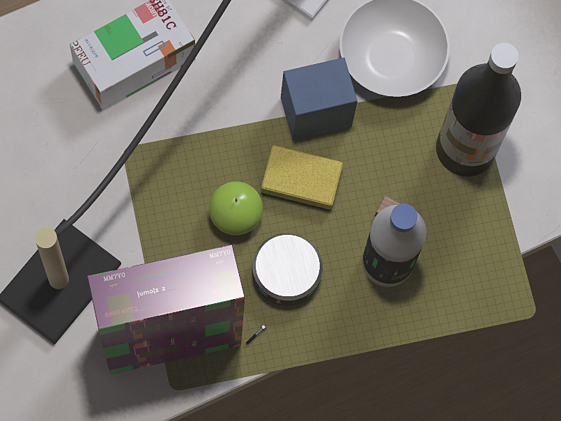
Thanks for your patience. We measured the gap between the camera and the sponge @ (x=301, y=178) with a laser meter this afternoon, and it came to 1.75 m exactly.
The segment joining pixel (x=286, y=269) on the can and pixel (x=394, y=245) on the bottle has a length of 0.13 m.
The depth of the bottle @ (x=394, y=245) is 1.63 m.
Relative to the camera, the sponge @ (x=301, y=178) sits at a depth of 1.75 m.
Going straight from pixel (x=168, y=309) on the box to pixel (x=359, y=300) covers 0.27 m.
